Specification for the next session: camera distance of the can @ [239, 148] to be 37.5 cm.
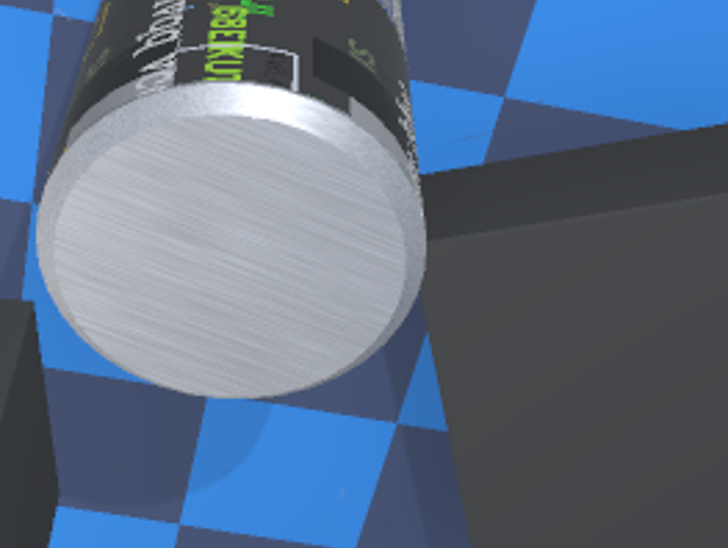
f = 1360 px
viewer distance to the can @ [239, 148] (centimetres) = 23.8
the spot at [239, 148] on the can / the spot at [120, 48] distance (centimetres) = 3.9
